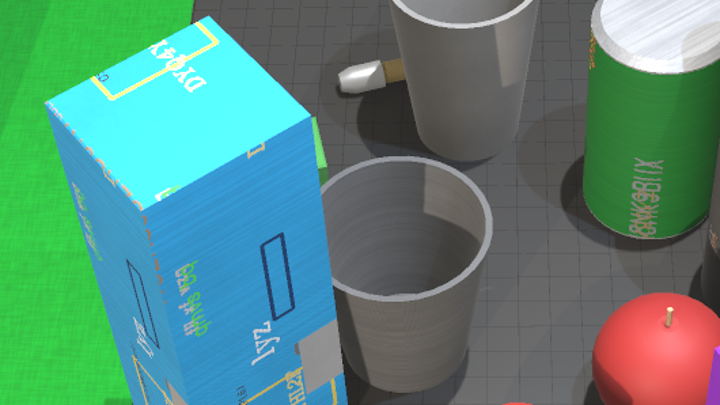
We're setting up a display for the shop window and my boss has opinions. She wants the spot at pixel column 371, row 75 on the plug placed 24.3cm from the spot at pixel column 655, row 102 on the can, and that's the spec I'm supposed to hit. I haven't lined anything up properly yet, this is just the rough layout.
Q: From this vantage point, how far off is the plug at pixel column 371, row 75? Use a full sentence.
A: Measured from the camera, the plug at pixel column 371, row 75 is 93.5cm away.
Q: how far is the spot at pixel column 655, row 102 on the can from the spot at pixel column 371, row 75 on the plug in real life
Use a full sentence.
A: From the spot at pixel column 371, row 75 on the plug to the spot at pixel column 655, row 102 on the can it is 19.6cm.
